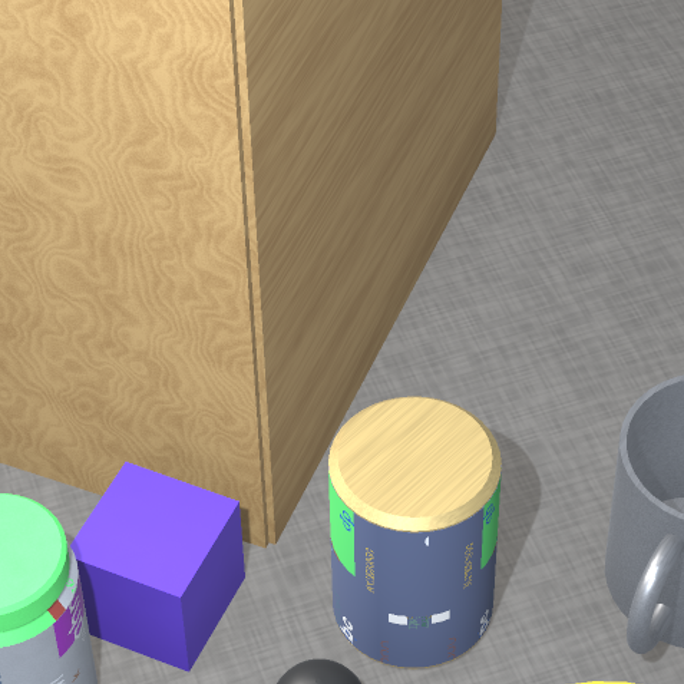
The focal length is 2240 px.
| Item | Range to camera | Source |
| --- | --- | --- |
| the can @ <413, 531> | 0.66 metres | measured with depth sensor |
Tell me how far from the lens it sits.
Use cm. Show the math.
Distance from the camera ≈ 66.0 cm (given)
There's nothing to calculate: the depth is 66.0 cm.
